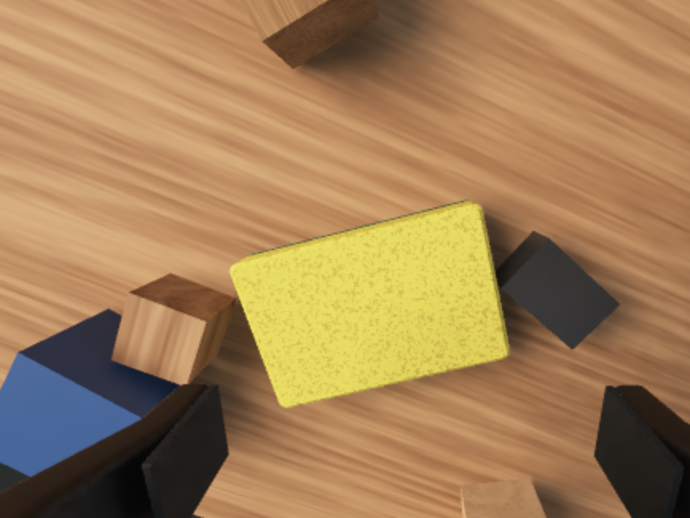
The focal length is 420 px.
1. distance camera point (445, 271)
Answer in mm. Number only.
181
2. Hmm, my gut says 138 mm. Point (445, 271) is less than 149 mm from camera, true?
no
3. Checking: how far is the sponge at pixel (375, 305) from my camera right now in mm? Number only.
188
